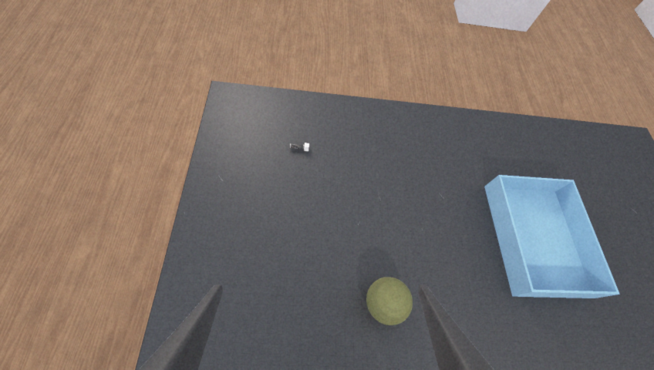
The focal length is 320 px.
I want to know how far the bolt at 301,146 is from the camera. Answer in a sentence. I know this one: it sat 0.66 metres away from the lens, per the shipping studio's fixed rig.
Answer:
No need to estimate: it's 0.66 metres.
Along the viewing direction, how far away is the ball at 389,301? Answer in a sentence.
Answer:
The depth is 0.48 metres.
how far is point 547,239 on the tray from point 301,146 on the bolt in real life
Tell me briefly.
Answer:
Straight line: 0.54 metres.
